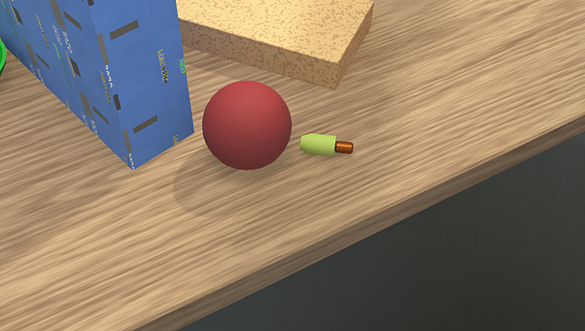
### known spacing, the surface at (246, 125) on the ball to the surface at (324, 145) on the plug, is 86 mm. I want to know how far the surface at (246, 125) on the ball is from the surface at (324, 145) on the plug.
86 mm

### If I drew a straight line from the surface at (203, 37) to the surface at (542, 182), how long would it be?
approximately 1624 mm

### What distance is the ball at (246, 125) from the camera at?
approximately 491 mm

